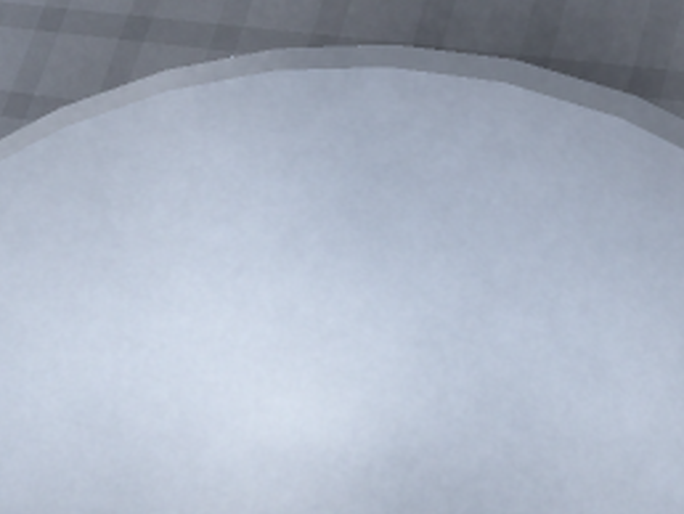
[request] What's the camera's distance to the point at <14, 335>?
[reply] The camera is 17.2cm from the point at <14, 335>.
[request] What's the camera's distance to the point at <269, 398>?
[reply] Somewhere near 18.5cm.
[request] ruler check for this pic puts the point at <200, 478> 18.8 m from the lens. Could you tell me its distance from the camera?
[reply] About 18.8cm, going by the photo. Is 18.8 m a typo?
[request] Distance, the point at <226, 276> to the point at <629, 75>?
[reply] ~8.2cm
